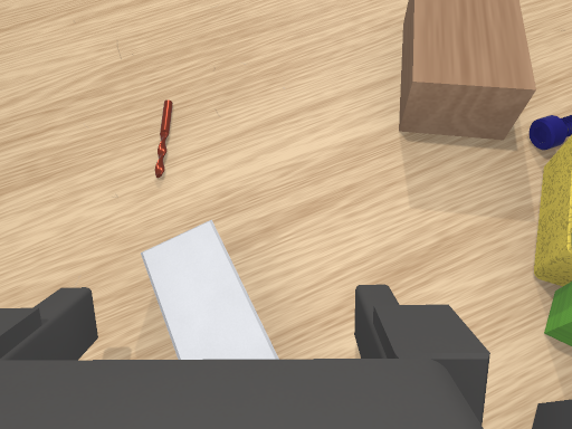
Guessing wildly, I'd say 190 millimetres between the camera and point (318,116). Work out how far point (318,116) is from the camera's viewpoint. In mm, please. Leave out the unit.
255

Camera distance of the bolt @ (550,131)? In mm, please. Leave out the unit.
217

